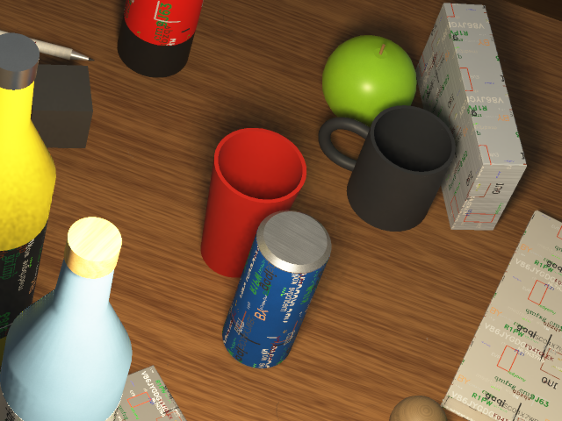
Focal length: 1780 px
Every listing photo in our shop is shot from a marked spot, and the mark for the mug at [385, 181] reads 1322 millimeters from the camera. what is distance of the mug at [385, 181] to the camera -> 1322 millimeters.
